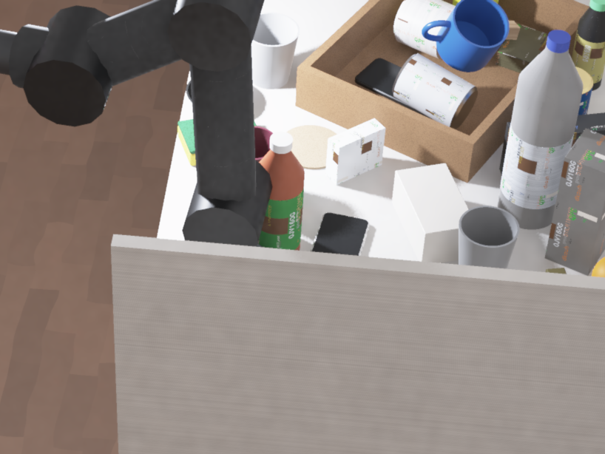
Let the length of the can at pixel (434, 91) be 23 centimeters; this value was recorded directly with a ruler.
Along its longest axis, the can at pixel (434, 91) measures 23 centimeters.
